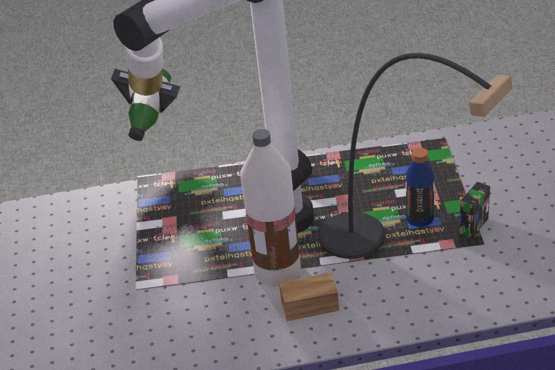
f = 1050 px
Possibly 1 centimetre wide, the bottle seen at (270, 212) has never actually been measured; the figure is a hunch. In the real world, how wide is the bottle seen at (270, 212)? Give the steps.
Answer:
Distance from the camera: about 183.7 cm
Edge pixels: (246, 210), (293, 204)
Apparent size = sqrt((293 - 246)^2 + (210 - 204)^2) = 47 px
Physical size = distance from the camera * apparent size / focal length = 183.7 * 47 / 1050 = 8.2 cm
